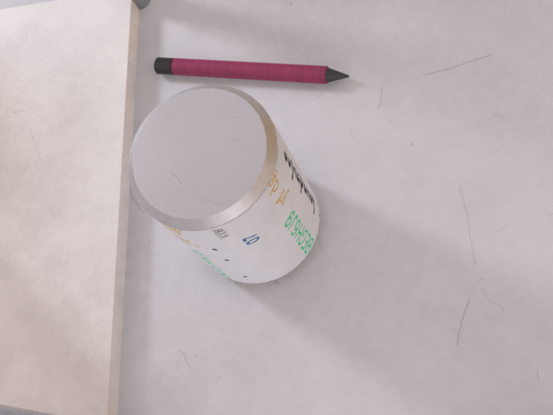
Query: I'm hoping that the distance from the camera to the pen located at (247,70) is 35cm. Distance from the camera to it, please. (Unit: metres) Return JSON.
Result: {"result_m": 0.501}
